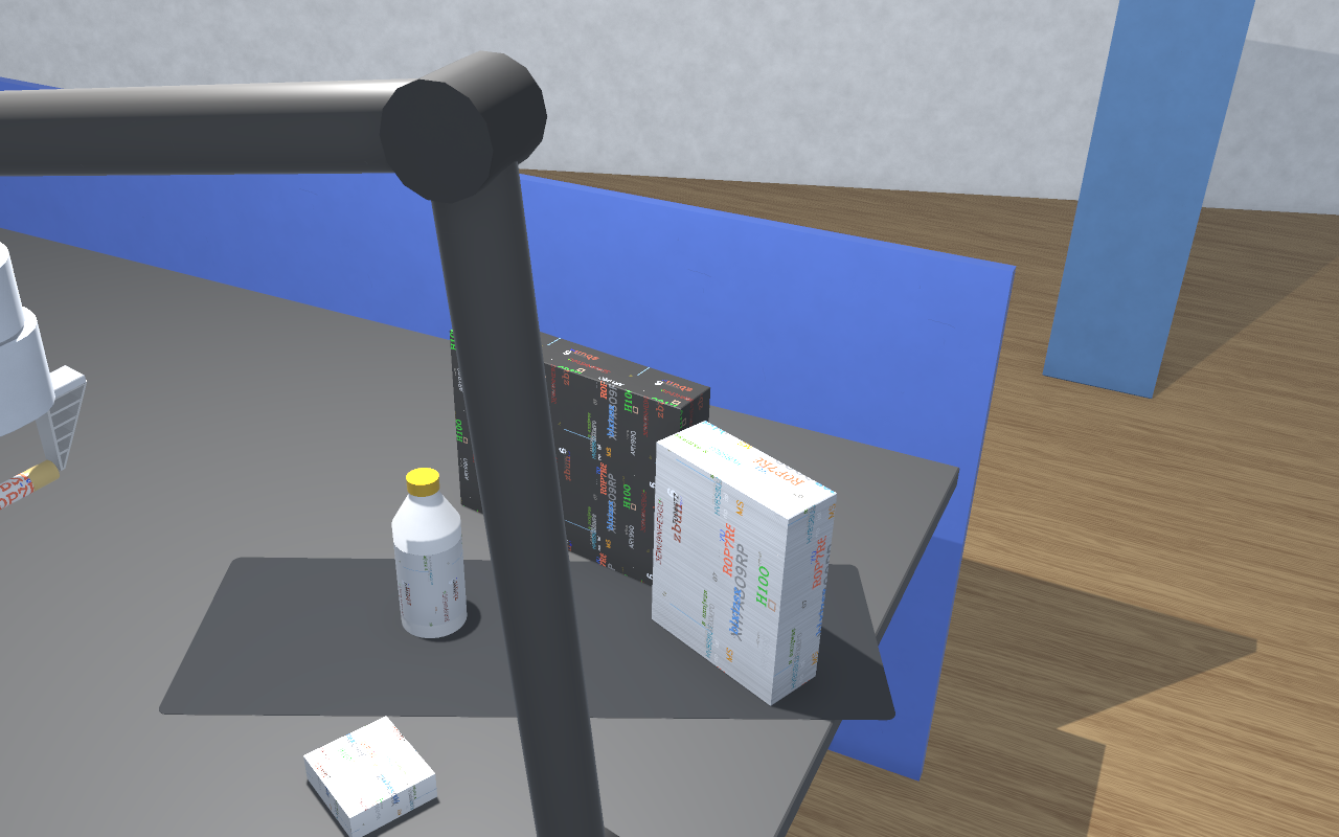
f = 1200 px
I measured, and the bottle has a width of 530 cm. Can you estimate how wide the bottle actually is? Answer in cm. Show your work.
530 cm can't be right, so I'll go by the picture.
Depth ~ 112.2 cm
Edges: (395, 555), (462, 550)
Span in pixels = sqrt((462 - 395)**2 + (555 - 550)**2) = 67 px
Actual span = depth * span in pixels / focal length = 112.2 * 67 / 1200 = 6.3 cm
